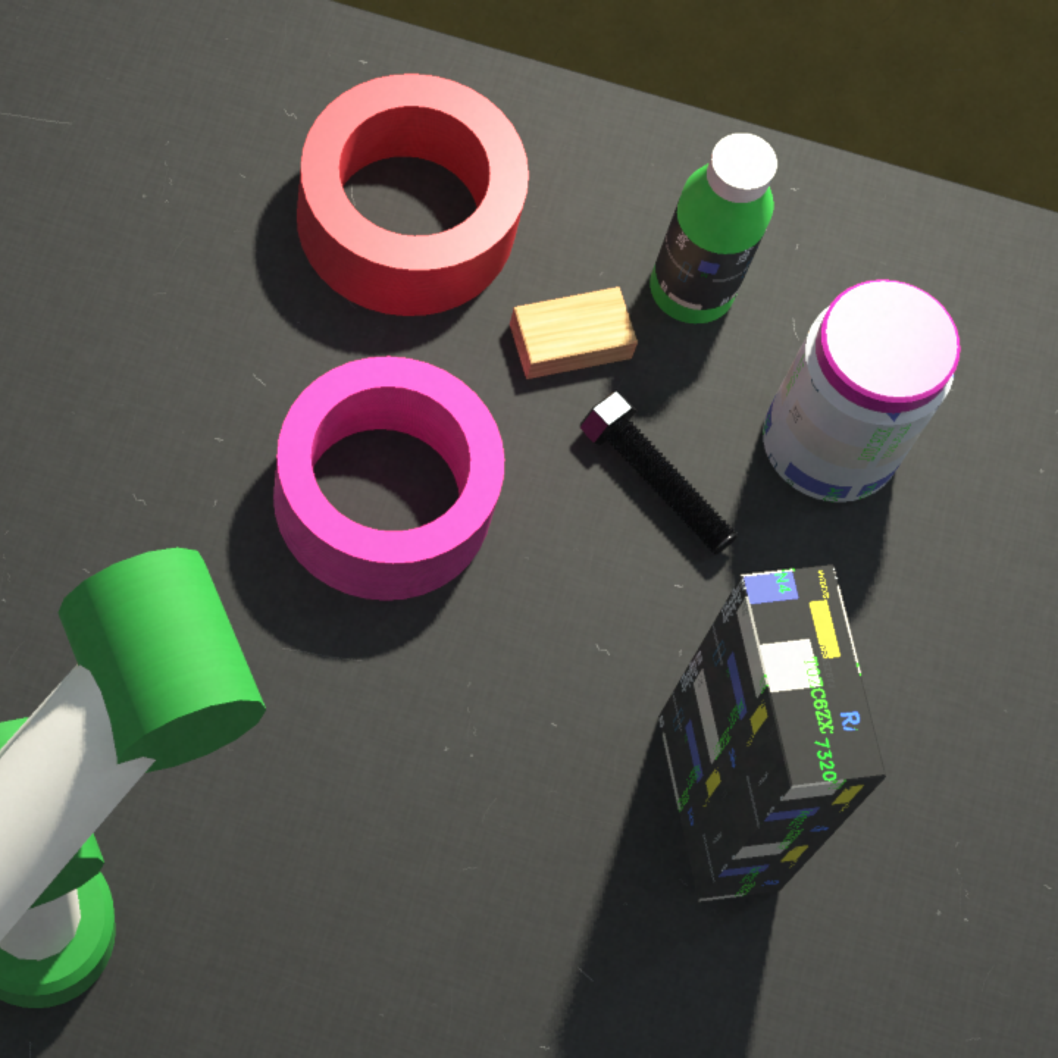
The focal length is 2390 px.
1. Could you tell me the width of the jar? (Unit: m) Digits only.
0.067
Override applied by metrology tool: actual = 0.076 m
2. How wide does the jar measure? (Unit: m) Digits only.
0.076
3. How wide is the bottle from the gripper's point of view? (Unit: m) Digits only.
0.049
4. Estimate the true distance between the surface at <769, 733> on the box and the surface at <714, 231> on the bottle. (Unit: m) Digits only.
0.331
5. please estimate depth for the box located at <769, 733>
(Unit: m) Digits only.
1.087
